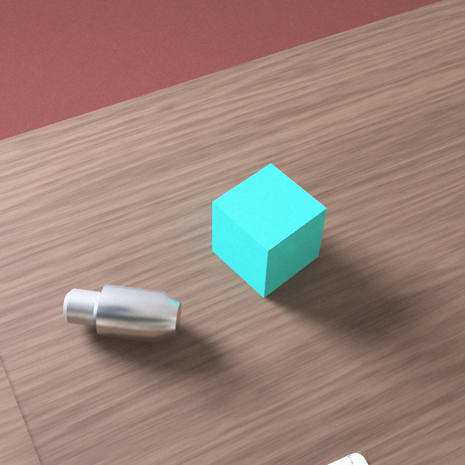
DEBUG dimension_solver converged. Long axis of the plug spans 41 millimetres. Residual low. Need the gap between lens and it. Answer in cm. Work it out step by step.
True span = 4.1 cm (as stated)
Edges: (63, 304), (180, 319)
Span in pixels = sqrt((180 - 63)^2 + (319 - 304)^2) = 118 px
Focal length: about 810 px
Depth = focal length * true span / span in pixels = 810 * 4.1 / 118 = 28.1 cm
